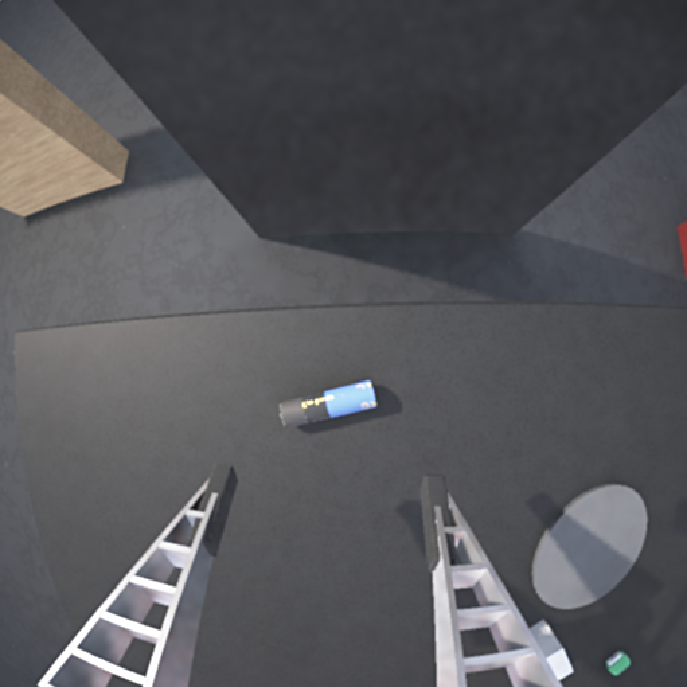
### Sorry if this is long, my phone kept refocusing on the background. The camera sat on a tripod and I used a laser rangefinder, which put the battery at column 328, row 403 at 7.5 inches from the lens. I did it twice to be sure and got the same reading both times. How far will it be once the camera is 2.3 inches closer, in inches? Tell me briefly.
That would be 5.2 inches.

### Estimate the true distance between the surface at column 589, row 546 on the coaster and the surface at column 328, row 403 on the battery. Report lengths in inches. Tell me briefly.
8.3 inches

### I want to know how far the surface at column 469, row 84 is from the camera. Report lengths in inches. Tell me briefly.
It's 16 inches away.

